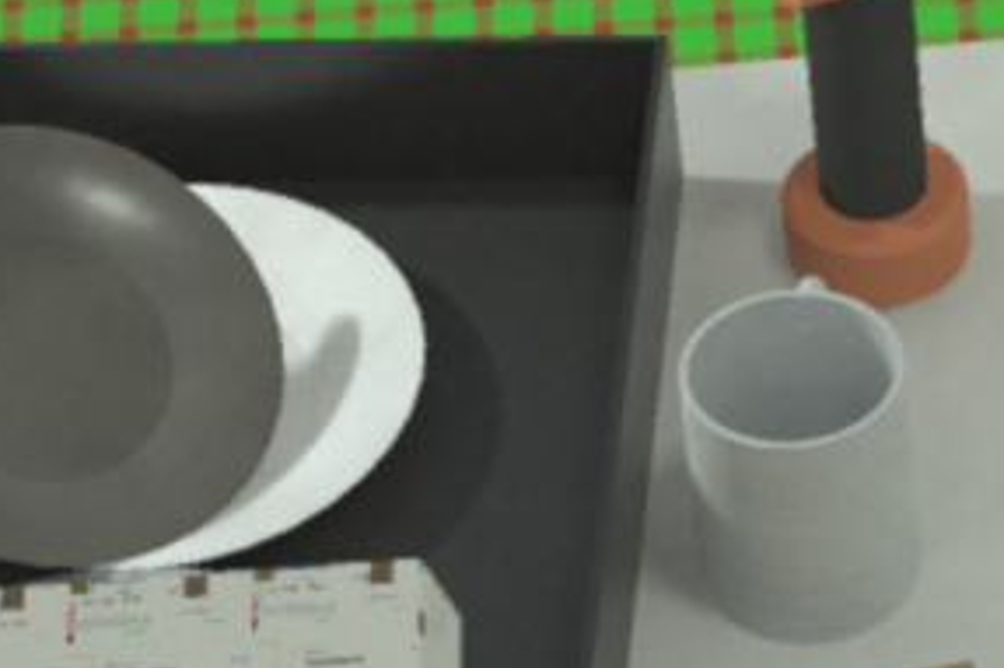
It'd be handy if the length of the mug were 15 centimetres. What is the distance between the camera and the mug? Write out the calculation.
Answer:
Real size ≈ 12.8 cm
Opposite edges: (784, 290), (816, 642)
Apparent size = √((816 − 784)² + (642 − 290)²) = 353 px
Focal length ≈ 6180 px
Distance from the camera = focal length × real size / apparent size = 6180 × 12.8 / 353 = 224.1 cm
